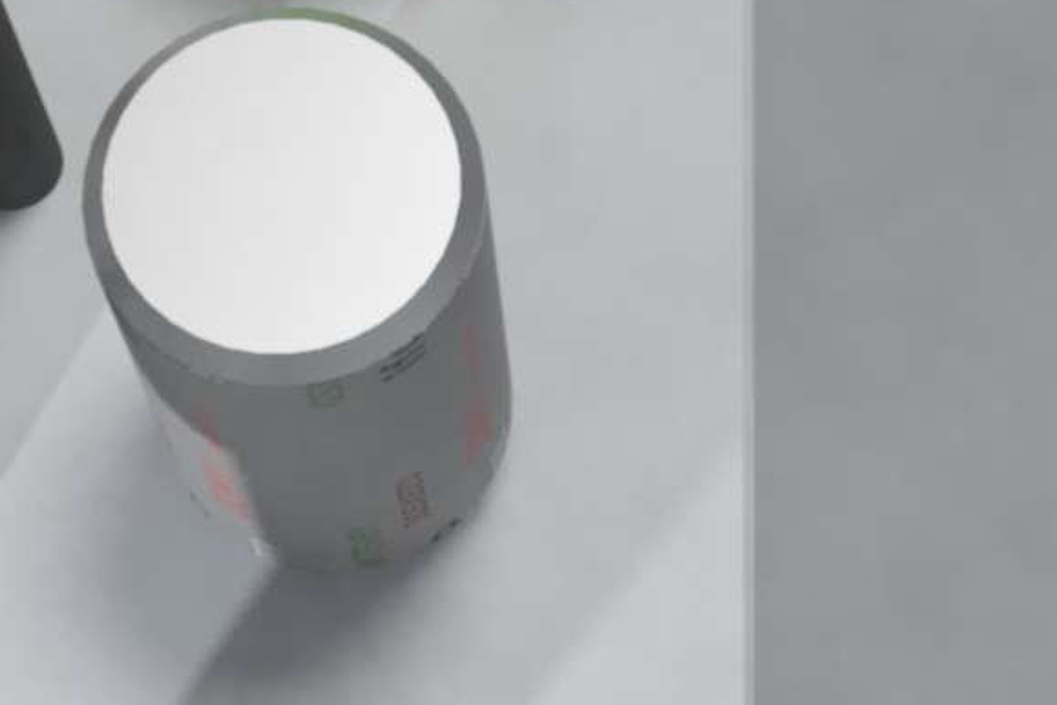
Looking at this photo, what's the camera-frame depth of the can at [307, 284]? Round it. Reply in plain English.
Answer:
Relative to the camera, the can at [307, 284] sits at a depth of 0.63m.
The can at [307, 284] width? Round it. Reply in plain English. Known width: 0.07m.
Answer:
Edge to edge, the can at [307, 284] spans 0.07m.
